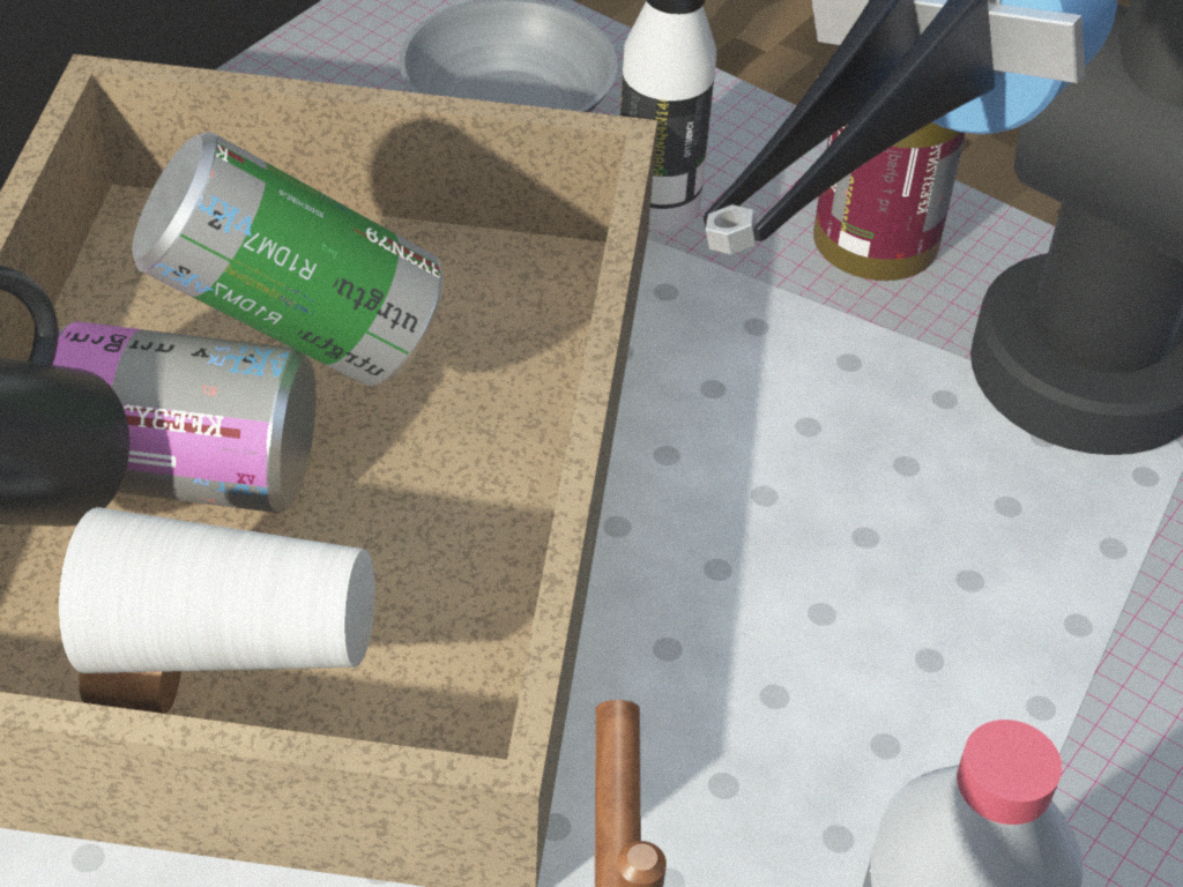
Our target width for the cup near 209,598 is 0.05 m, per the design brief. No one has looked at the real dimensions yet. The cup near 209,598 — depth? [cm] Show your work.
True size ≈ 5.5 cm
Edges: (216, 526), (216, 669)
Apparent size = 669 - 526 = 143 px
Focal length ≈ 1940 px
Depth = focal length * true size / apparent size = 1940 * 5.5 / 143 = 74.6 cm
